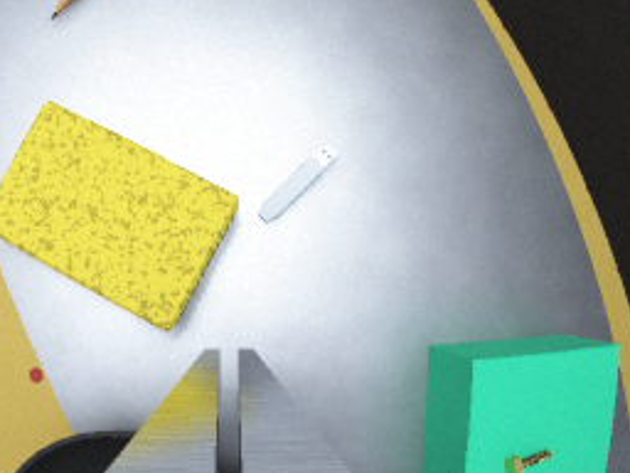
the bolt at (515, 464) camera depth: 21.2 centimeters
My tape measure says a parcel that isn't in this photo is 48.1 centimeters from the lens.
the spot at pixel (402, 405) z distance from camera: 27 centimeters
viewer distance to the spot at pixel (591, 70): 51.4 centimeters
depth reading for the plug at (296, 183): 25.5 centimeters
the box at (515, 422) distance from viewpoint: 22.4 centimeters
